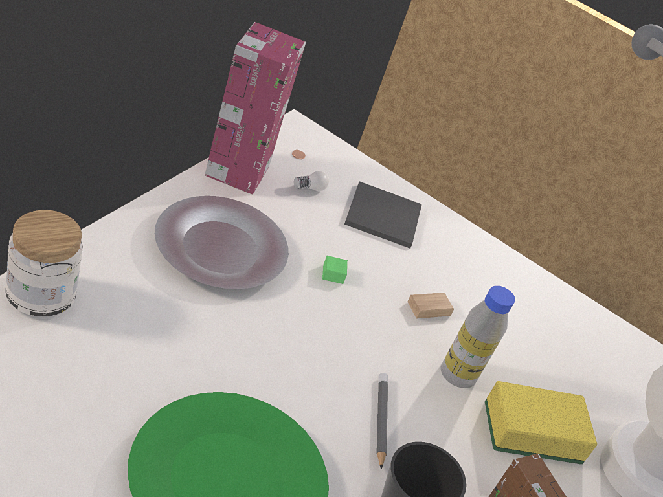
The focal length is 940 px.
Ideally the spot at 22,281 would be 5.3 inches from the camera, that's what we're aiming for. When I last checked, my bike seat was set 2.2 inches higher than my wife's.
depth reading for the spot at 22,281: 37.4 inches
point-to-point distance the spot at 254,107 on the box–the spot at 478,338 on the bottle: 15.4 inches
